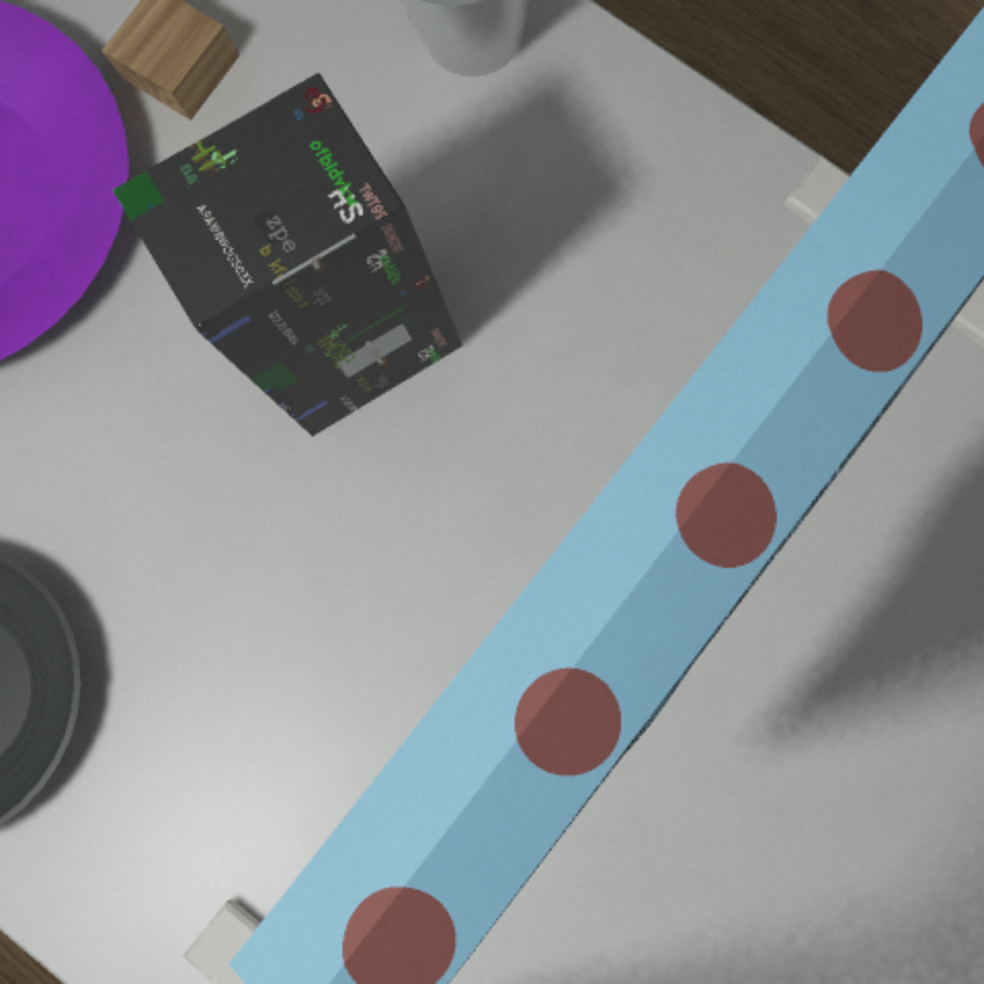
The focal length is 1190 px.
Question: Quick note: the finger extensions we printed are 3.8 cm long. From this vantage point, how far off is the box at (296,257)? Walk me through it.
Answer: Real span ≈ 8.6 cm
Opposite edges: (192, 324), (400, 200)
Apparent span = sqrt((400 - 192)^2 + (324 - 200)^2) = 242 px
Depth = focal length * real span / apparent span = 1190 * 8.6 / 242 = 42.3 cm
